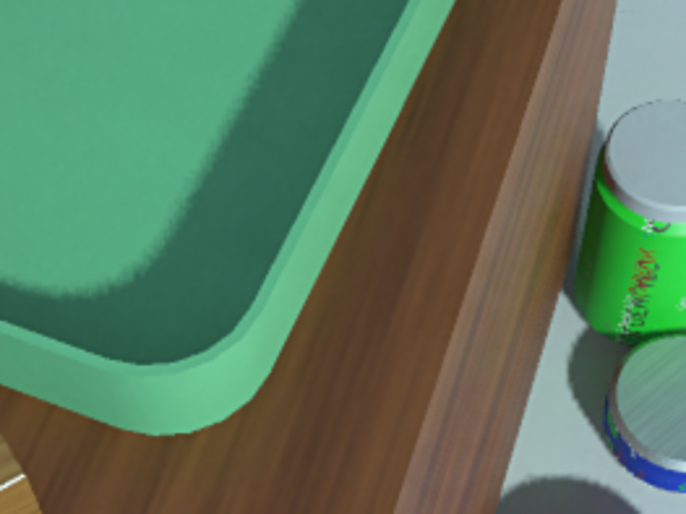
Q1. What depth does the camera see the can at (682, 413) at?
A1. 88.8 centimeters

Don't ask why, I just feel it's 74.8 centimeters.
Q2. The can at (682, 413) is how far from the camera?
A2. 88.8 centimeters

